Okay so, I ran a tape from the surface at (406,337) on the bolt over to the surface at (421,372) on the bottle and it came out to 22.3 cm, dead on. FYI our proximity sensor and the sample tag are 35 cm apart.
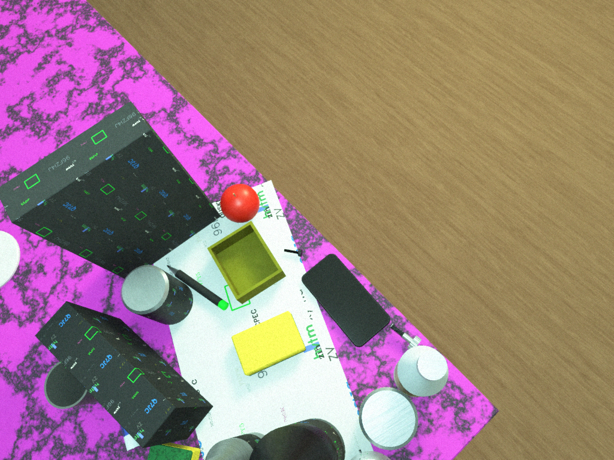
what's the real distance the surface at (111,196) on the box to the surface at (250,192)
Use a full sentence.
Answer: The straight-line distance between the surface at (111,196) on the box and the surface at (250,192) is 23.5 cm.
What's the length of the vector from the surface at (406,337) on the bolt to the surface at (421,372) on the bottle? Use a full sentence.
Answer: The distance from the surface at (406,337) on the bolt to the surface at (421,372) on the bottle is 22.3 cm.
